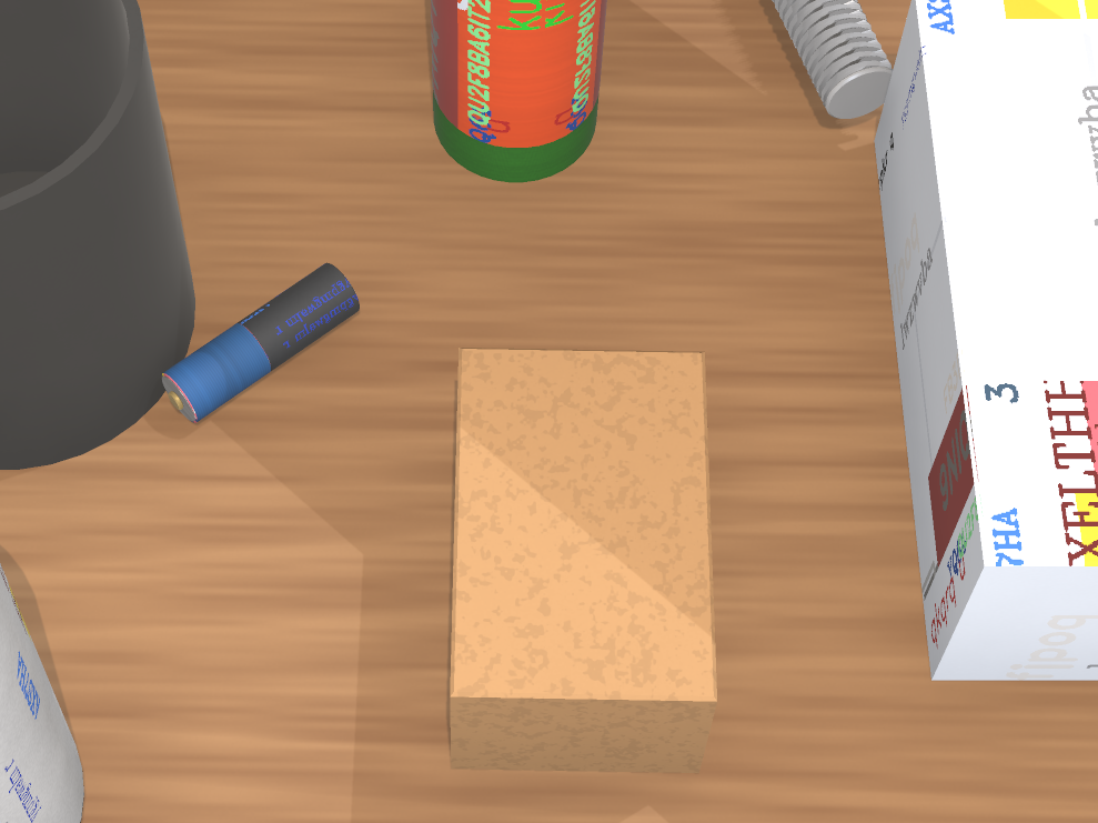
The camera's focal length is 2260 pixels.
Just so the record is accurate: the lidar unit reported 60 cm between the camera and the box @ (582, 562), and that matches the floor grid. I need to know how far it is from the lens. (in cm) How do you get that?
Distance ≈ 60.0 cm, as given
No estimate is needed, so the answer is 60.0 cm.
